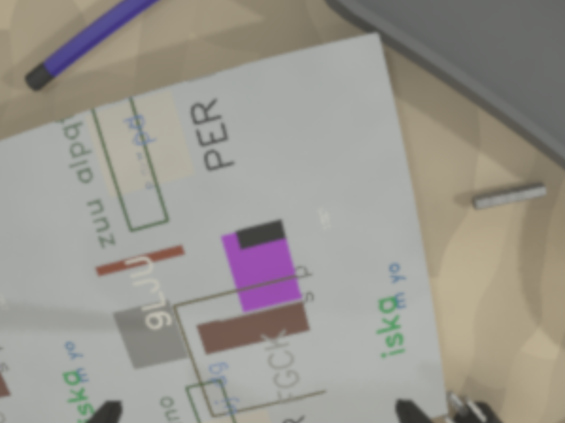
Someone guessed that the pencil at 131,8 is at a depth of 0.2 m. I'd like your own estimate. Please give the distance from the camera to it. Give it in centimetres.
The pencil at 131,8 sits about 21.2 cm away.
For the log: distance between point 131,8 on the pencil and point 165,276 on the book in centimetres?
Roughly 10.4 cm.
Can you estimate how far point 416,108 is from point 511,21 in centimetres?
Roughly 5.5 cm in a straight line.
